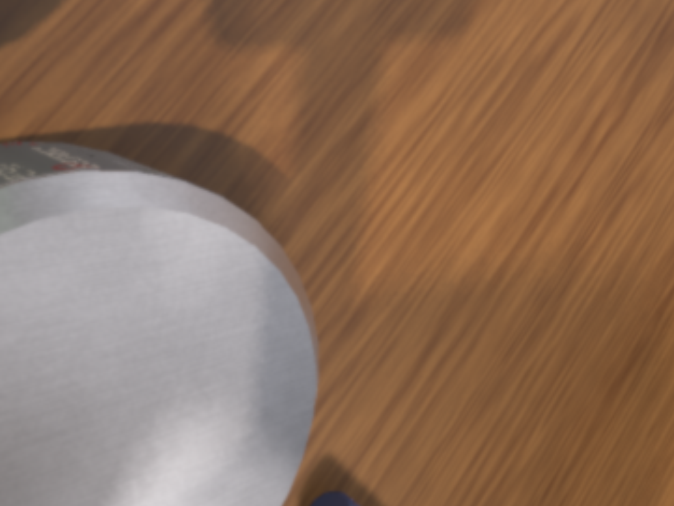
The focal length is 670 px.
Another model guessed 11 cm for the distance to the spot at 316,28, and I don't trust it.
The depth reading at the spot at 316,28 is 14 cm.
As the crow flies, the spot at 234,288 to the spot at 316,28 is 7 cm.
